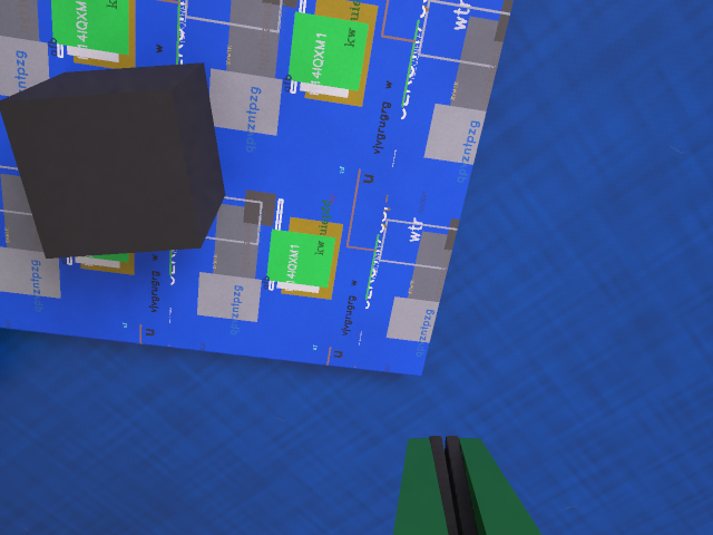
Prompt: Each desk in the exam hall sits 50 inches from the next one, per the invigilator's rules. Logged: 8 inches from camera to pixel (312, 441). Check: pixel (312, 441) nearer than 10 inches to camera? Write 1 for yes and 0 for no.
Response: 1

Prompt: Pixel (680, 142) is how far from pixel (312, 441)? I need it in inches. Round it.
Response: 5 inches

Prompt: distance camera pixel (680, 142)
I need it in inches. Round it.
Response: 6 inches

